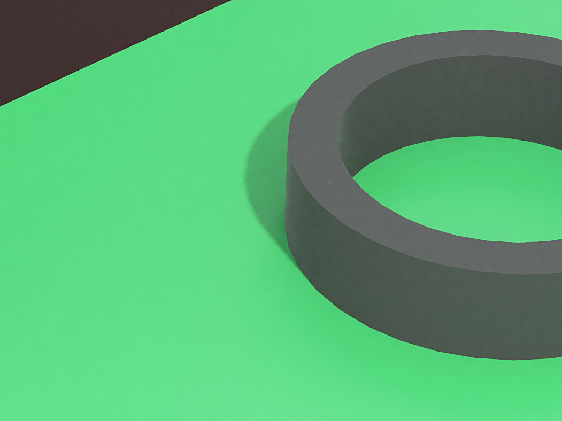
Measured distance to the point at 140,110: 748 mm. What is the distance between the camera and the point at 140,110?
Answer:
748 mm from the camera.
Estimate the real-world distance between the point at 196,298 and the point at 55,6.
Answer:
I get 631 mm.
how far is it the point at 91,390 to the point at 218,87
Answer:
Straight line: 143 mm.
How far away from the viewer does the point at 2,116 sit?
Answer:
The camera is 744 mm from the point at 2,116.
